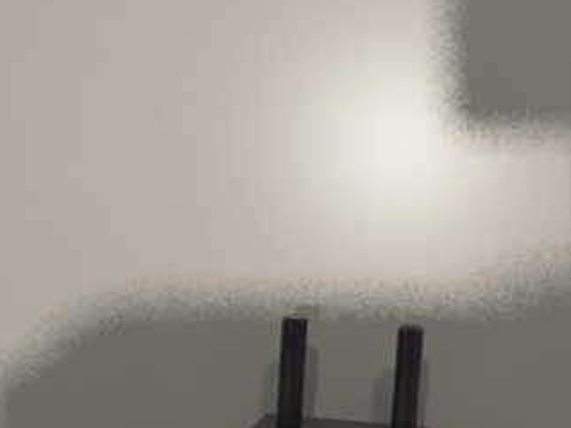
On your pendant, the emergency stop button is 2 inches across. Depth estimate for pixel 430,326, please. 6.9 inches
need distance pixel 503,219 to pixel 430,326 0.9 inches
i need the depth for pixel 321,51 6.9 inches
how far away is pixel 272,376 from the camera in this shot 7.2 inches
